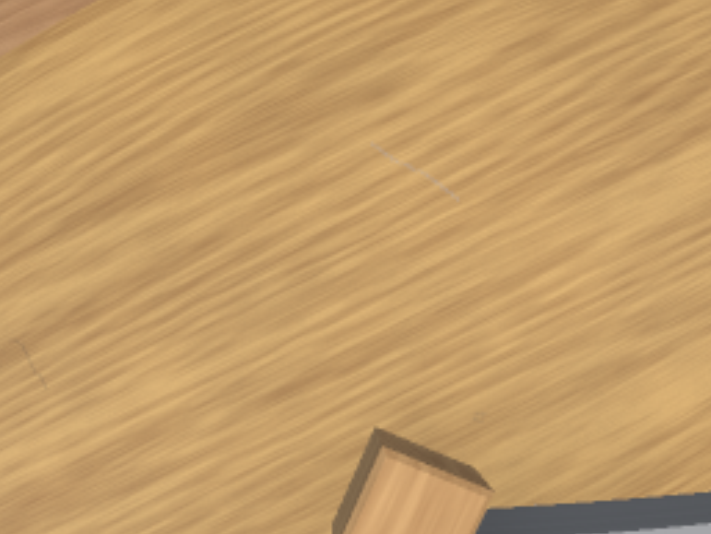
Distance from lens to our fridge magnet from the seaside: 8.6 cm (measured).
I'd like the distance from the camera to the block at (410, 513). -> Approx. 14.4 cm.
